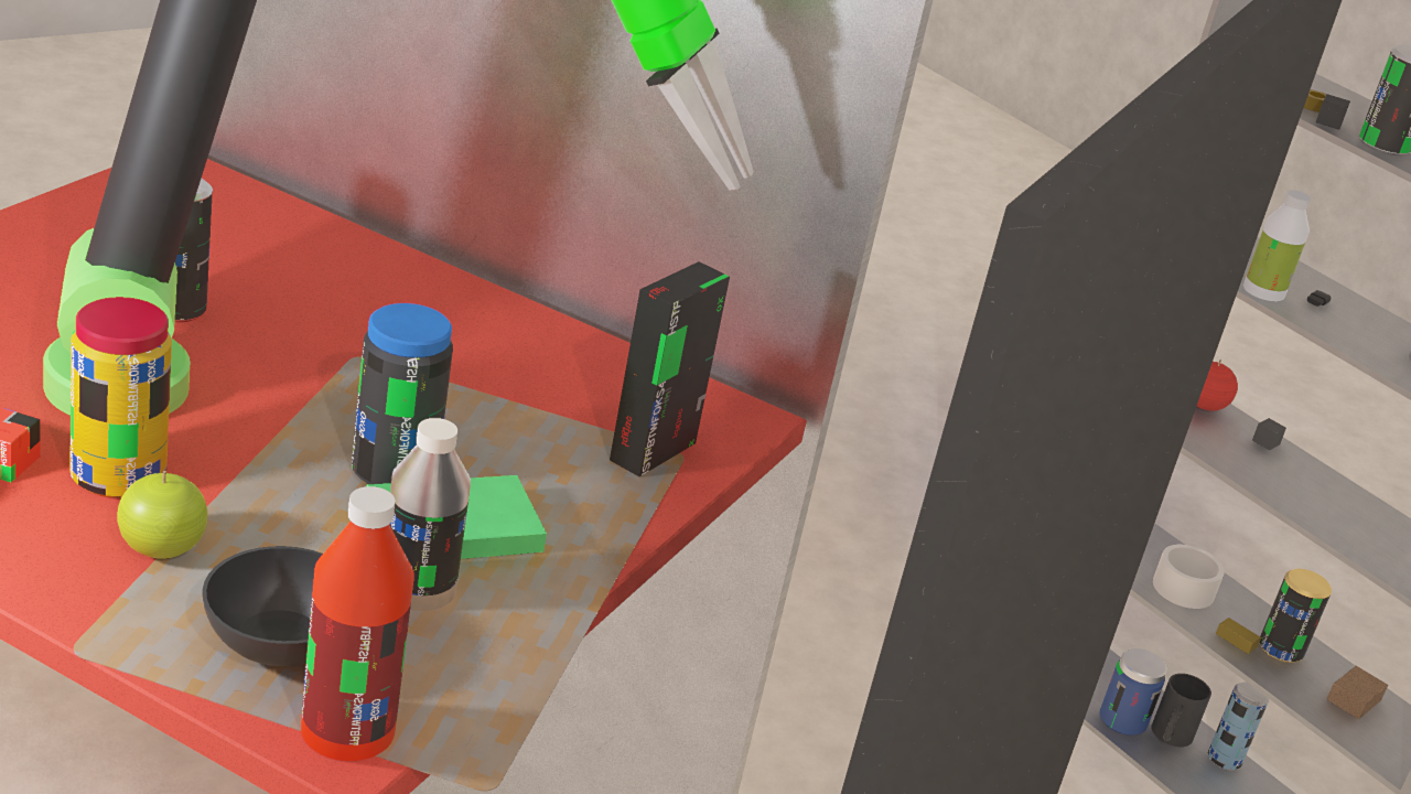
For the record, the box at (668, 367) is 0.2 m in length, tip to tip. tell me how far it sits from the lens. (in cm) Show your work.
Physical span = 20.0 cm (as stated)
Edge pixels: (646, 473), (688, 266)
Span in the image = sqrt((688 - 646)^2 + (473 - 266)^2) = 211 px
Focal length ≈ 1920 px
Depth = focal length * physical span / span in the image = 1920 * 20.0 / 211 = 182.0 cm
